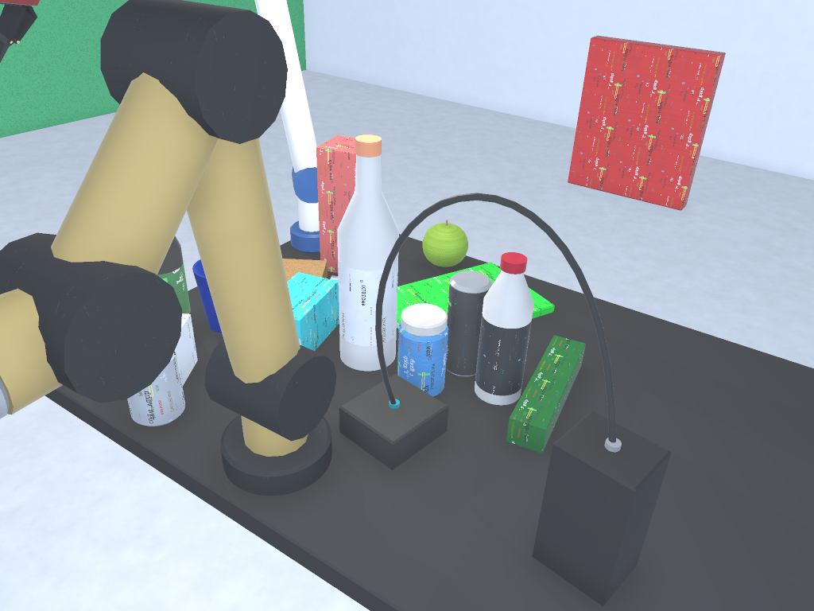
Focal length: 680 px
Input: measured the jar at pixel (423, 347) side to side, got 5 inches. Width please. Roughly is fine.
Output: 5 inches.
